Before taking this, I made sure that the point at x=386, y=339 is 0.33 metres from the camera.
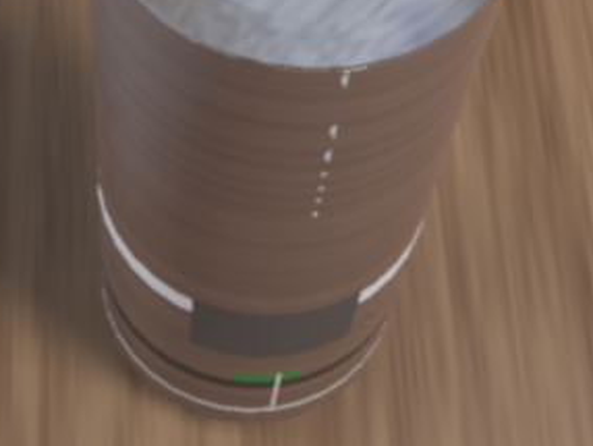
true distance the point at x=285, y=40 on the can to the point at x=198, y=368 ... 0.108 metres.
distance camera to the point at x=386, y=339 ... 0.33 metres.
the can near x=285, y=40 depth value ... 0.198 metres.
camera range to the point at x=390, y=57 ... 0.2 metres.
